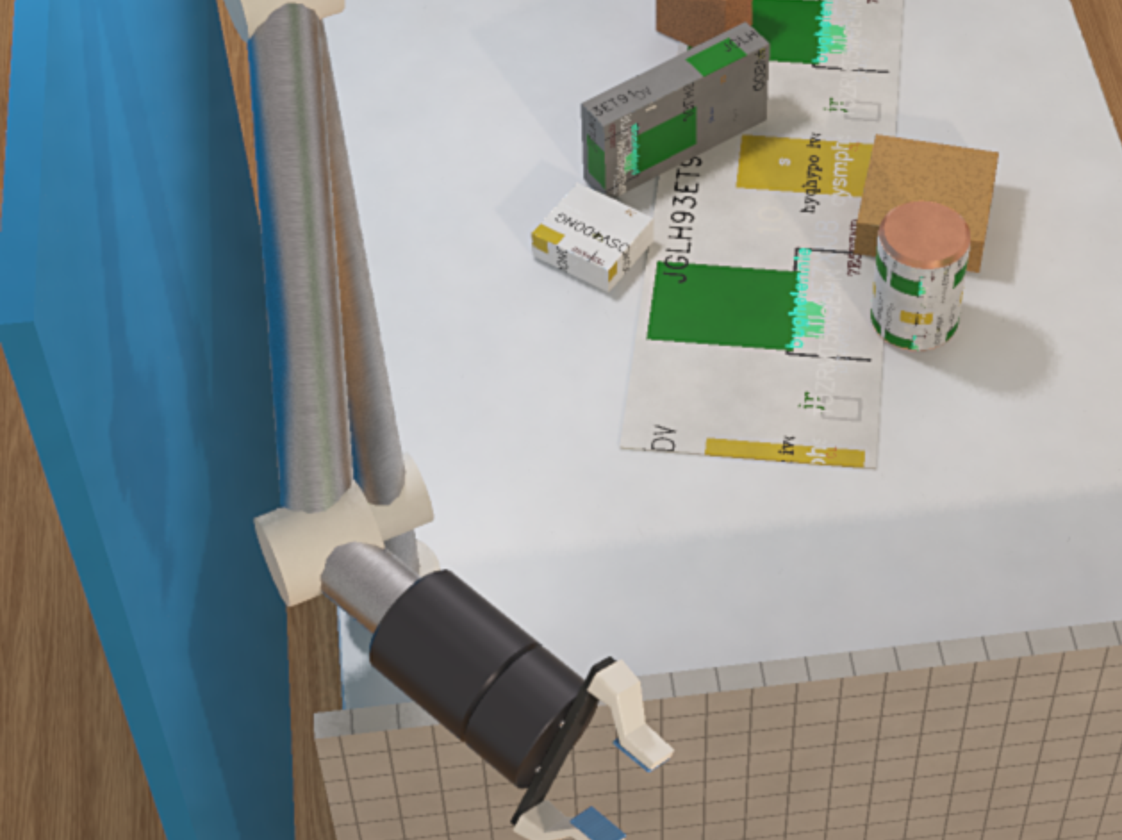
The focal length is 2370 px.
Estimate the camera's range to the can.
1.89m
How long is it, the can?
0.12m
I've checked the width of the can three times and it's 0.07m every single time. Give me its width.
0.07m
